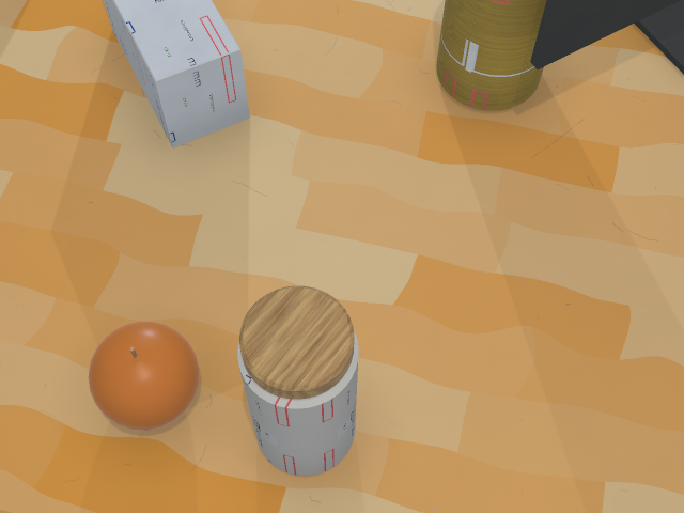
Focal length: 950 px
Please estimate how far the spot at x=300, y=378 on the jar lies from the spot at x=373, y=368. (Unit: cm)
About 16.4 cm.

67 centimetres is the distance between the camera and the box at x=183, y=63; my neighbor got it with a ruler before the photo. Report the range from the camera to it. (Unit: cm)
The depth is 67 cm.

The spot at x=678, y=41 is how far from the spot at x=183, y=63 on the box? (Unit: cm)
40.3 cm

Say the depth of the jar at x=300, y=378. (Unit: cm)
Depth: 48 cm.

